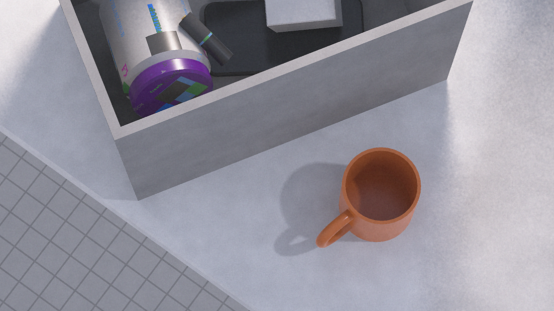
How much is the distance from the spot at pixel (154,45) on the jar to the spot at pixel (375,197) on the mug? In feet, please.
0.9 ft
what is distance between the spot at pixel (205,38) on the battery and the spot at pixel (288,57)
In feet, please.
0.5 ft
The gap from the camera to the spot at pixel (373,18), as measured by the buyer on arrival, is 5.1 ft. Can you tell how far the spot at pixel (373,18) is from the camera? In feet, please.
5.1 ft
